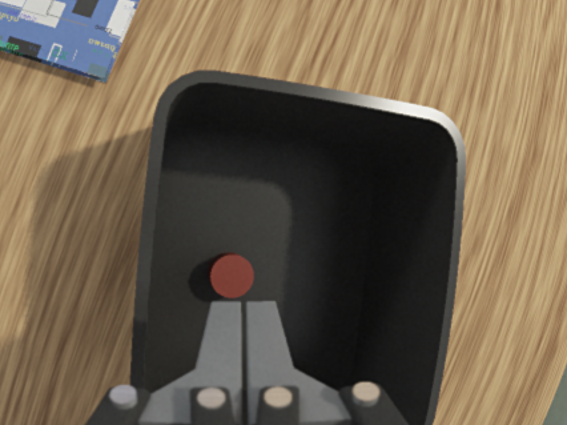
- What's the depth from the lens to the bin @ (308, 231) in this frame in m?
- 0.215 metres
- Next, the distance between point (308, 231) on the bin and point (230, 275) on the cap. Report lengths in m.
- 0.044 metres
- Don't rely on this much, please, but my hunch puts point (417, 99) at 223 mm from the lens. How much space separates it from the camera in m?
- 0.235 metres
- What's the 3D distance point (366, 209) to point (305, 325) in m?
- 0.063 metres
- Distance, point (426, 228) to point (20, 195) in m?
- 0.173 metres
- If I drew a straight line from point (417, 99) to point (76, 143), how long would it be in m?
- 0.172 metres
